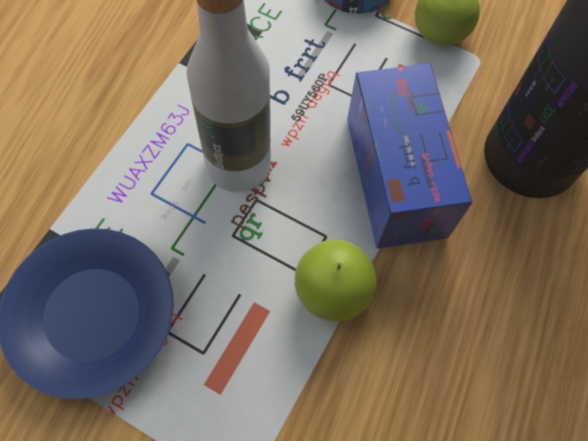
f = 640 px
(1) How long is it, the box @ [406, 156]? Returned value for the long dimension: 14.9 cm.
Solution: That's given as 14.9 cm.
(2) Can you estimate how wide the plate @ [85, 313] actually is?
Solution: 13.9 cm
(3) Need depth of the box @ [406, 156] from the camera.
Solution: 50.4 cm from the camera.
